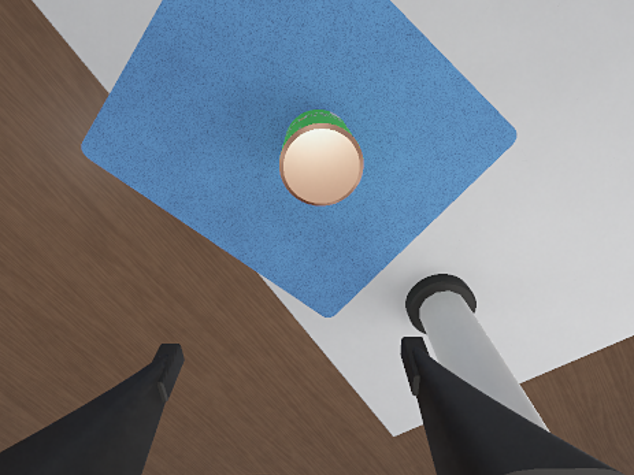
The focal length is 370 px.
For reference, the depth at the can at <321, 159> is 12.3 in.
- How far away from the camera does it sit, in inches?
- 12.3 in.
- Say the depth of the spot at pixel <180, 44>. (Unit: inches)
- 14.4 in.
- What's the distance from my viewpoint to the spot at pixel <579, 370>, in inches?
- 59.1 in.
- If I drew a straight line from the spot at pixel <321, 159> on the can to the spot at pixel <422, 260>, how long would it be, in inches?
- 9.5 in.
